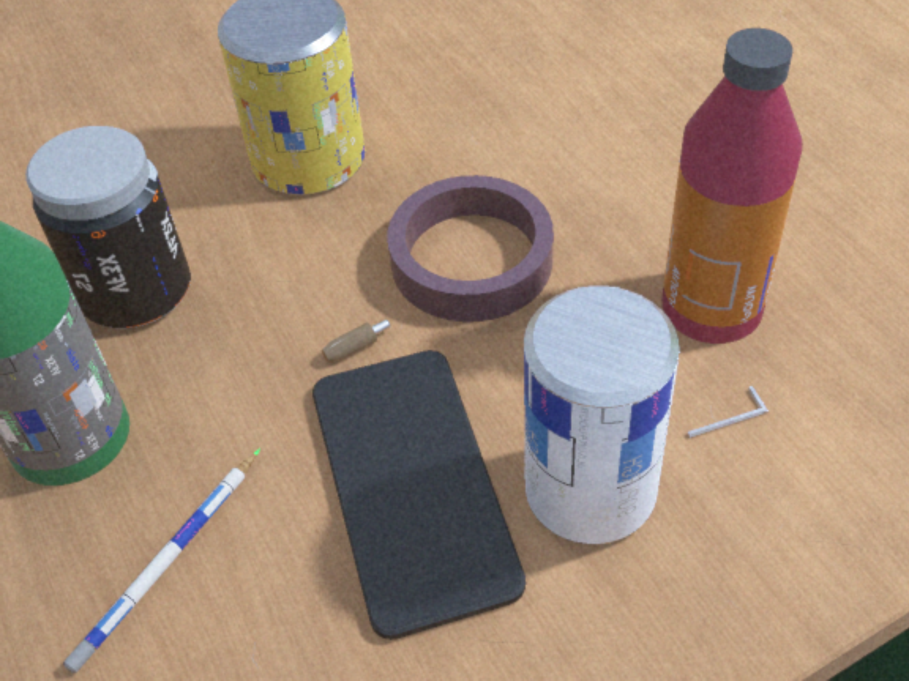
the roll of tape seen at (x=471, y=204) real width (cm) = 9.4
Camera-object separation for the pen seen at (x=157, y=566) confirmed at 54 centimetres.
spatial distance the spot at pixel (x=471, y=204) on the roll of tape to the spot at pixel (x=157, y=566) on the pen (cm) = 28.2
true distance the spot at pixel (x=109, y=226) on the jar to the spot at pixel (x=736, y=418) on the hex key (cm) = 34
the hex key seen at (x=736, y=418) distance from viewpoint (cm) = 59.5
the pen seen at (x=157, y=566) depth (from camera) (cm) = 54
